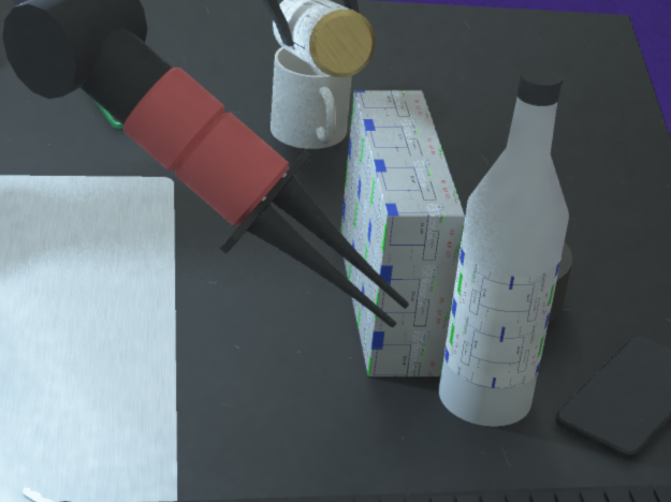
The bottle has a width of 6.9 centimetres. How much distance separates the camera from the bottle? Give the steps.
True size = 6.9 cm (from the question)
Edge pixels: (462, 237), (560, 253)
Apparent size = √((560 - 462)² + (253 - 237)²) = 99 px
Focal length ≈ 1470 px
Distance from the camera = focal length × true size / apparent size = 1470 × 6.9 / 99 = 102.5 cm
